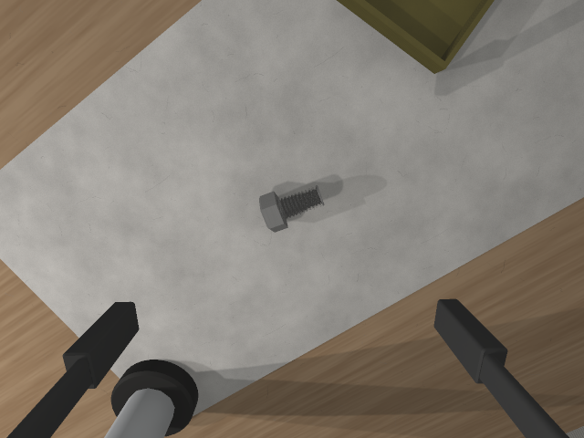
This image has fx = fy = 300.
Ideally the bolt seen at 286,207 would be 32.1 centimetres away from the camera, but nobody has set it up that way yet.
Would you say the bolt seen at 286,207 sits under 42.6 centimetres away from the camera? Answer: Yes.
